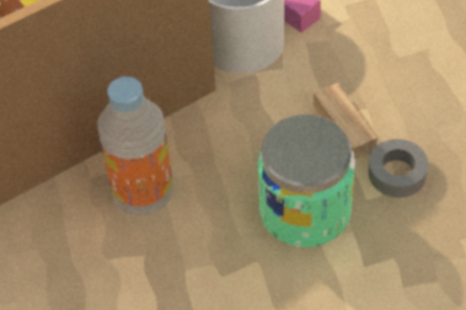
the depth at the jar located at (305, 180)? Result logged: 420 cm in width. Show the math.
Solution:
420 cm can't be right, so I'll go by the picture.
Real size ≈ 8.3 cm
Opposite edges: (258, 180), (352, 180)
Size in pixels = 352 - 258 = 94 px
Focal length ≈ 1160 px
Depth = focal length × real size / size in pixels = 1160 × 8.3 / 94 = 102.4 cm
